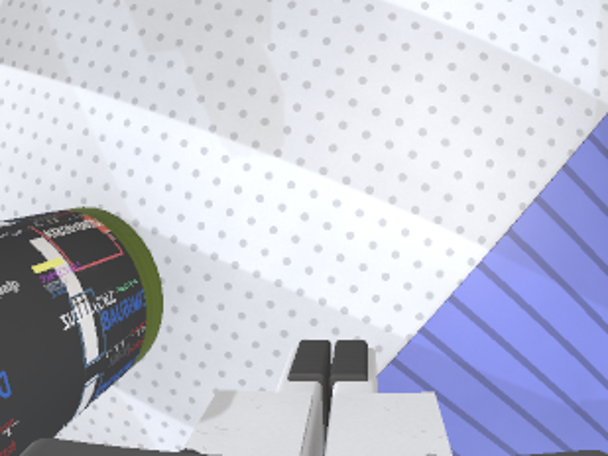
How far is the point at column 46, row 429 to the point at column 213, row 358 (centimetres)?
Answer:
7.9 cm.
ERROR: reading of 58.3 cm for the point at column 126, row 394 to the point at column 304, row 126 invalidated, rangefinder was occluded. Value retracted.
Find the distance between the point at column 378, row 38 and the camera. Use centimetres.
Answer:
15.7 cm.
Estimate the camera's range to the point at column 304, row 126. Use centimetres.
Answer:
16.4 cm.
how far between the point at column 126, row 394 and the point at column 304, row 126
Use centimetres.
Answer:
12.9 cm.
